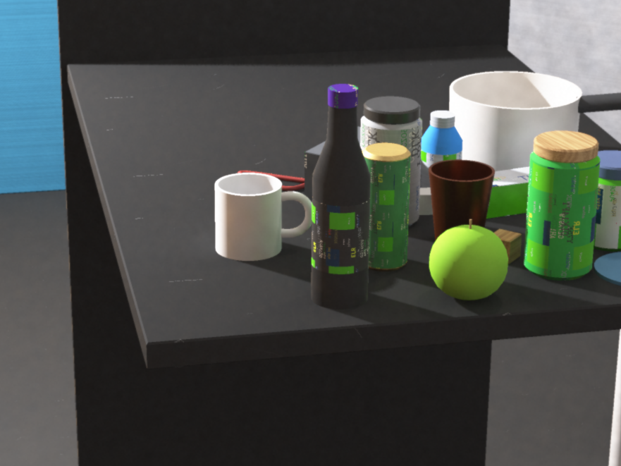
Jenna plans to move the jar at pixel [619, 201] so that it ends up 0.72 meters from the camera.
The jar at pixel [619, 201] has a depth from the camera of 1.87 meters.
